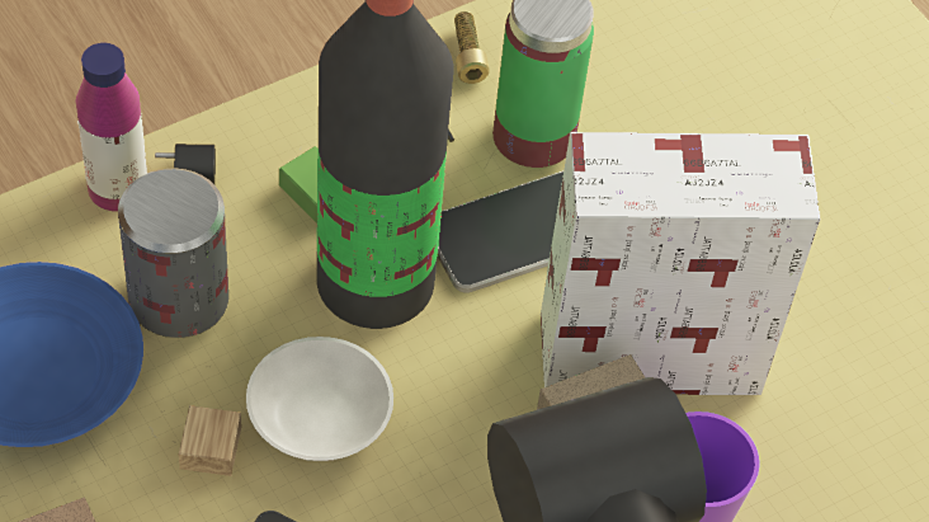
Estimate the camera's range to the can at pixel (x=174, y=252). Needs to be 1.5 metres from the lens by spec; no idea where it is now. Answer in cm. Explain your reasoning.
True size: about 7.1 cm
Edges: (124, 255), (226, 250)
Size in pixels = sqrt((226 - 124)^2 + (255 - 250)^2) = 102 px
Focal length: about 2150 px
Distance = focal length * true size / size in pixels = 2150 * 7.1 / 102 = 149.7 cm
